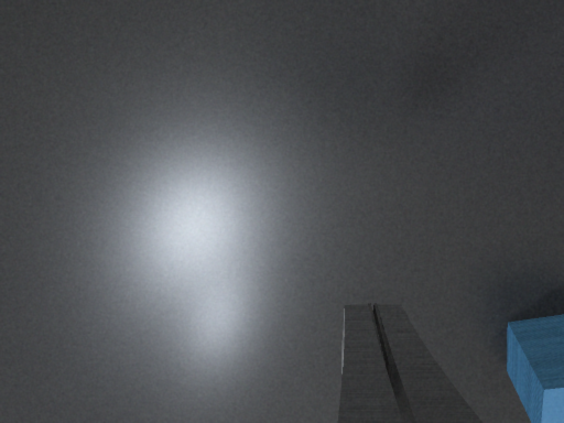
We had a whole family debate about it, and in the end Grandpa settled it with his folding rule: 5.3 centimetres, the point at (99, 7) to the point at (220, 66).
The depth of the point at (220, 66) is 18.3 centimetres.
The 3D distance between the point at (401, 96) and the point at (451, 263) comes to 10.1 centimetres.
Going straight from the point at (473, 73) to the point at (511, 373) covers 19.4 centimetres.
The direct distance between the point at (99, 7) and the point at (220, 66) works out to 5.3 centimetres.
